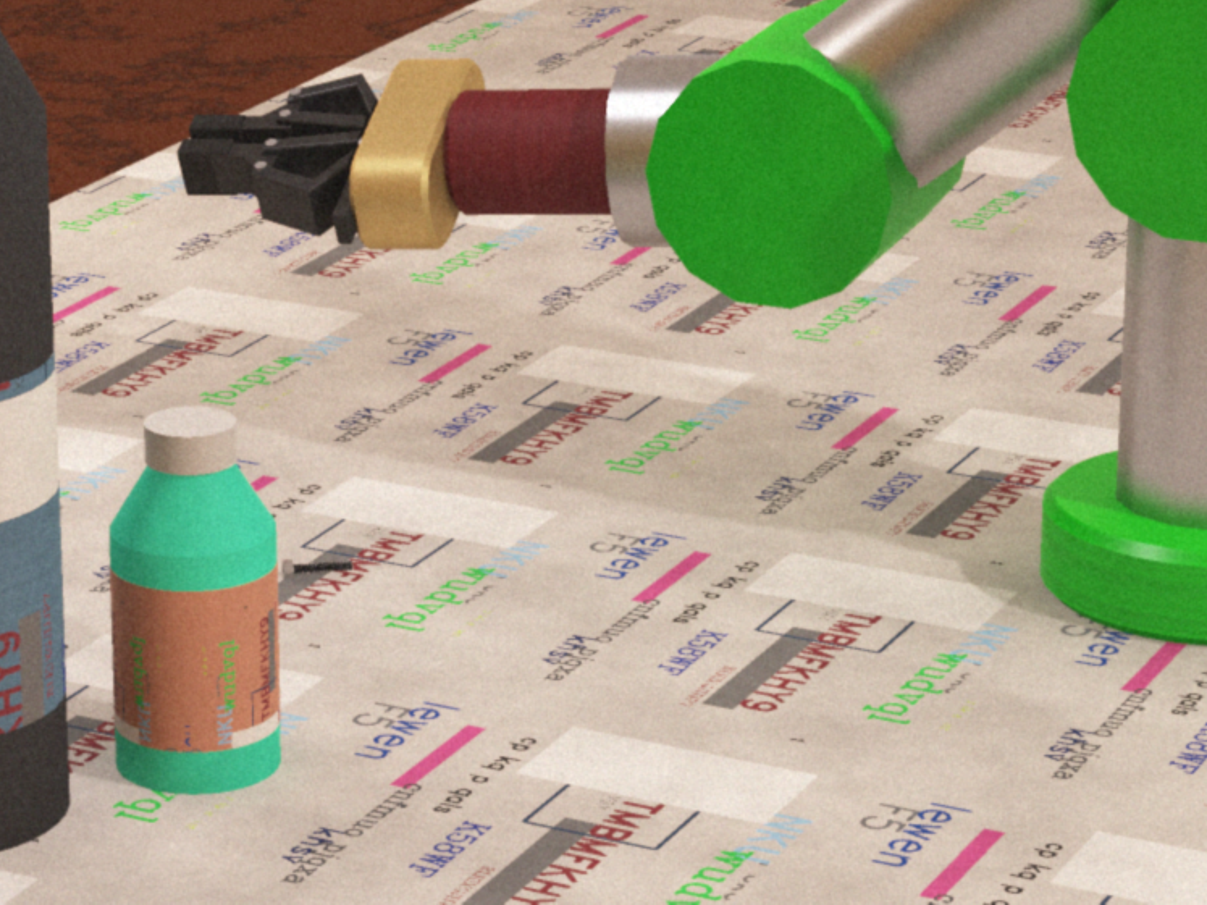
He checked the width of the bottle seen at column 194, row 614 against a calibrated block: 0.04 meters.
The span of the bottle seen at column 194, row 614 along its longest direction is 0.09 meters.
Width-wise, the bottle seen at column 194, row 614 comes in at 0.04 meters.
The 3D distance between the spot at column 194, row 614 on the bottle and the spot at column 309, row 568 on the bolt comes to 0.15 meters.
